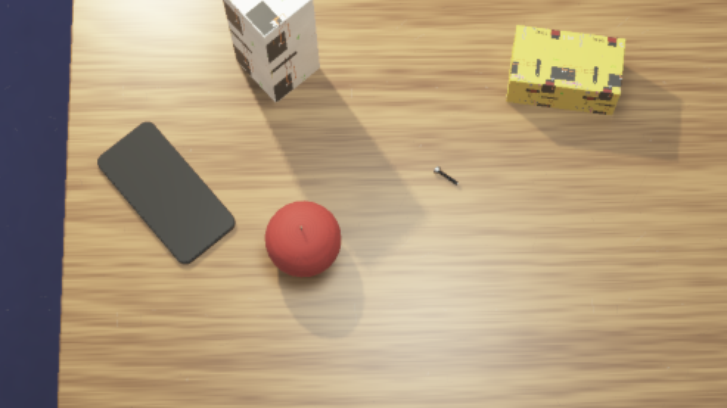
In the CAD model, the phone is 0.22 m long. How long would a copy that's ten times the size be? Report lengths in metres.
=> 2.2 m
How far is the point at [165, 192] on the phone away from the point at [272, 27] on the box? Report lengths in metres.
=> About 0.36 m
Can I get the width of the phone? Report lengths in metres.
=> About 0.11 m
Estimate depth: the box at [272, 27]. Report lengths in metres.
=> About 2.35 m
